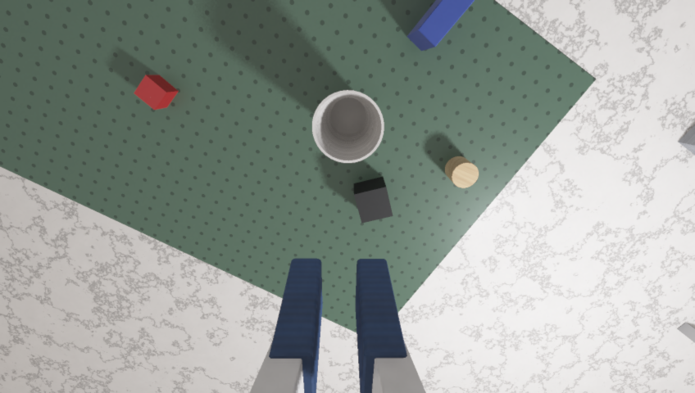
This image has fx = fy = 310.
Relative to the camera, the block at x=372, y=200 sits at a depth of 46 cm.
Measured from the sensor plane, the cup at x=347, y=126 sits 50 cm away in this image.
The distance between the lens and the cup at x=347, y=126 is 50 cm.
